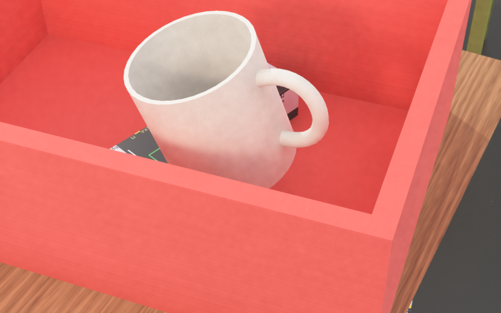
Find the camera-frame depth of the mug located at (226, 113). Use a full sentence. The distance between the lens and the mug located at (226, 113) is 47.6cm.
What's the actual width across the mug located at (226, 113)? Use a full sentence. The span of the mug located at (226, 113) from edge to edge is 12.3cm.
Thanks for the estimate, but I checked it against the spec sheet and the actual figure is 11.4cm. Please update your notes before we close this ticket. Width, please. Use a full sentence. Measured across, the mug located at (226, 113) comes to 11.4cm.
